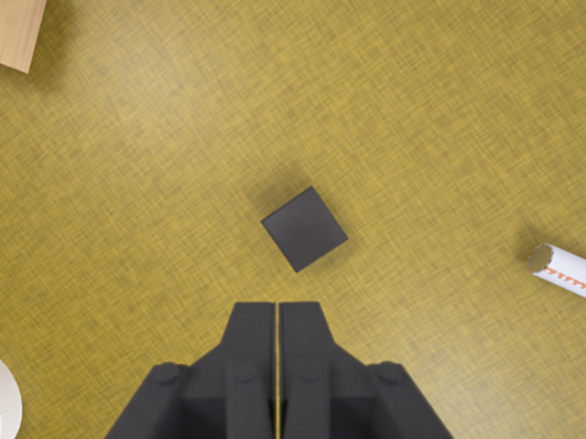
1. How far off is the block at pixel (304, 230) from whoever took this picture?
About 20.1 centimetres.
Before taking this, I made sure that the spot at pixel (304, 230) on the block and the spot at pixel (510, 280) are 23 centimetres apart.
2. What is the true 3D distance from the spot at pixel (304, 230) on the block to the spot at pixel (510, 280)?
23 centimetres.
